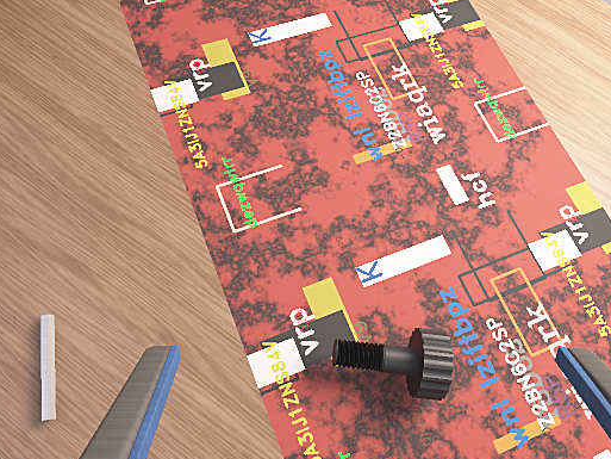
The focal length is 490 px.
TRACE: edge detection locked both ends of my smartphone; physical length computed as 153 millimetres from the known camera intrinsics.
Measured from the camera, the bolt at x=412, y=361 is 334 millimetres away.
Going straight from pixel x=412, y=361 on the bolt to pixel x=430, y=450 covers 68 millimetres.
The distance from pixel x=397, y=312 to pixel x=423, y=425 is 83 millimetres.
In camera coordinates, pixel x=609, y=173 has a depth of 443 millimetres.
